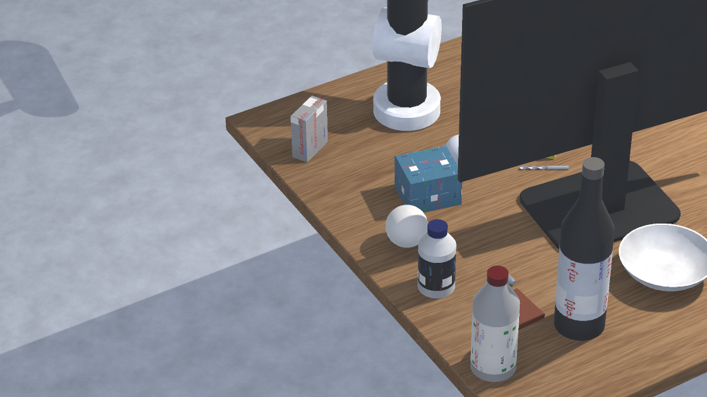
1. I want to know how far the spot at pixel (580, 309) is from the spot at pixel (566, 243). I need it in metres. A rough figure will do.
approximately 0.1 metres
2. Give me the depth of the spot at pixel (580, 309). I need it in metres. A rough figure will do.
approximately 2.6 metres
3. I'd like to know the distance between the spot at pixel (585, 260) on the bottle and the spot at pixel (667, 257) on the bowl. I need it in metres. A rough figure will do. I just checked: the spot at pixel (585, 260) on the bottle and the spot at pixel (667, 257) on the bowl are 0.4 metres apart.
0.4 metres
